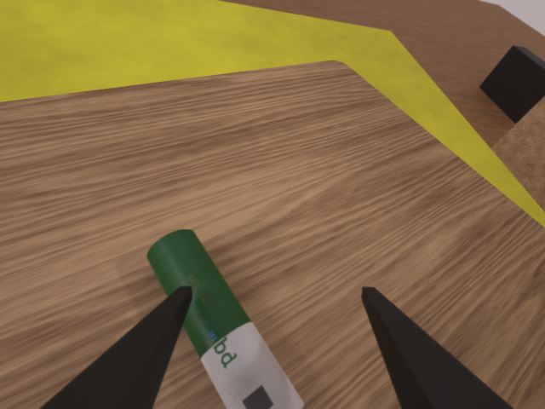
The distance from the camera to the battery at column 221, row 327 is 8.5 cm.
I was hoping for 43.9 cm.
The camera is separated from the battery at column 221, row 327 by 8.5 cm.
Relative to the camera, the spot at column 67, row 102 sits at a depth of 15.3 cm.
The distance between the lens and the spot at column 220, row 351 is 8.2 cm.
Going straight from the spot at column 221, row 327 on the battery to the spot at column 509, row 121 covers 276.6 cm.
